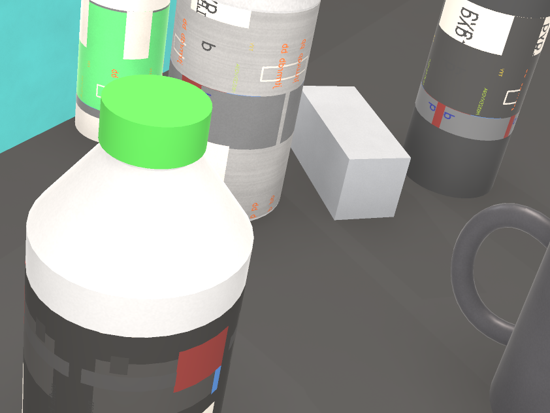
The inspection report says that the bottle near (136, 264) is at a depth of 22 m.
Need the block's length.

It's about 9.1 cm long.

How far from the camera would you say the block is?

I'd estimate 43.3 cm.

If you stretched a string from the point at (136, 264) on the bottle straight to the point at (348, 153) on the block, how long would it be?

Around 22.1 cm, point to point.

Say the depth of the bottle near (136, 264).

I think there's been a mix-up: it looks like 22.3 cm, not 22 m.

